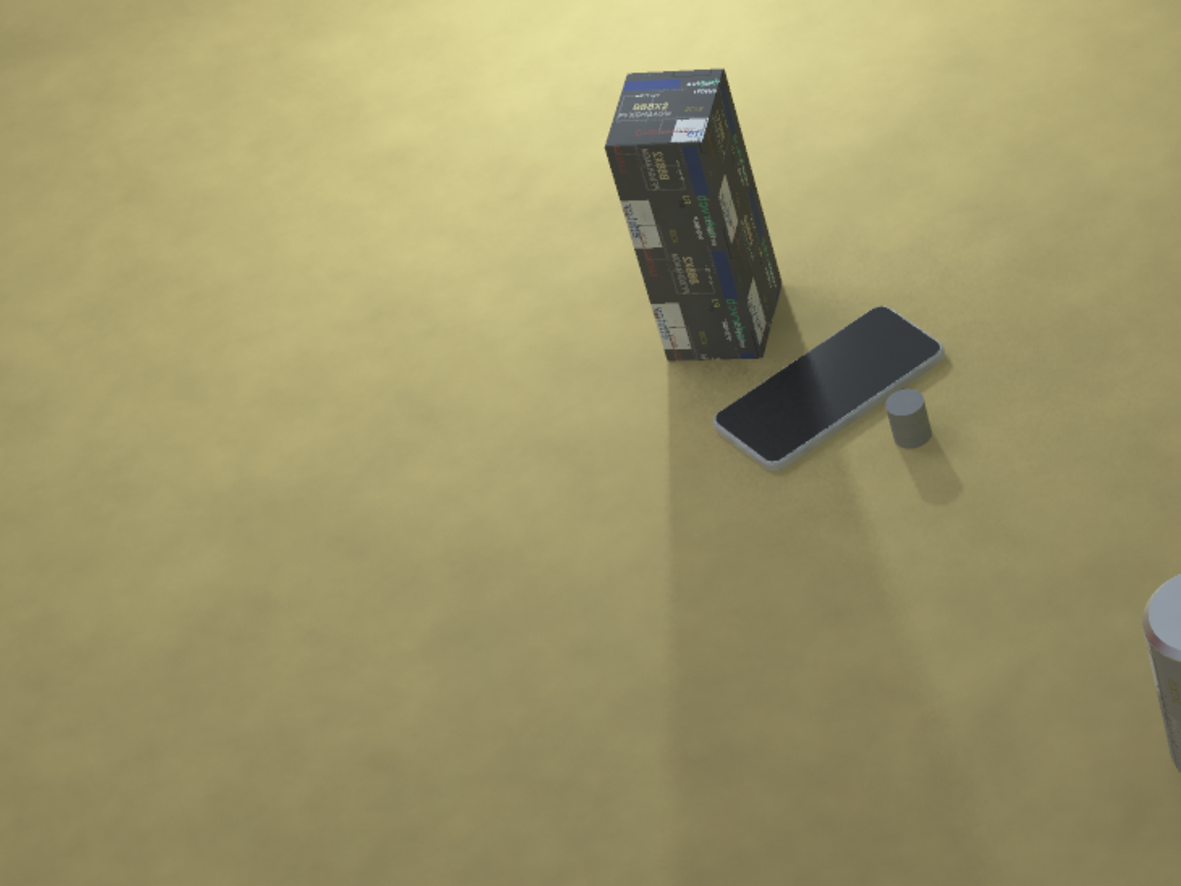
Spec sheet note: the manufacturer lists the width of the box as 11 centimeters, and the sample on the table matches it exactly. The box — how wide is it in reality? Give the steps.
Physical size = 11.0 cm (your figure)
So the width is 11.0 cm.
